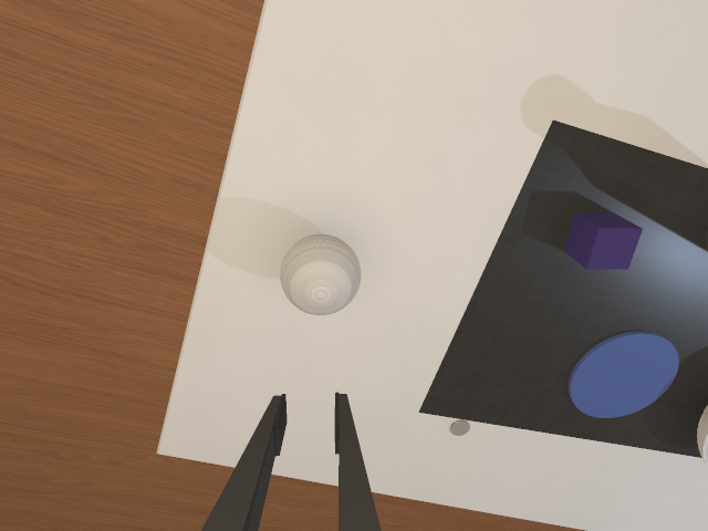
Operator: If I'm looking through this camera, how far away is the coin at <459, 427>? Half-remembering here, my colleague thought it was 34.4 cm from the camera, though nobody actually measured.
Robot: 41.6 cm.
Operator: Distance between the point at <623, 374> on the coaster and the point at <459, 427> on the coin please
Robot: 15.9 cm.
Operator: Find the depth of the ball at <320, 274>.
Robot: 27.2 cm.
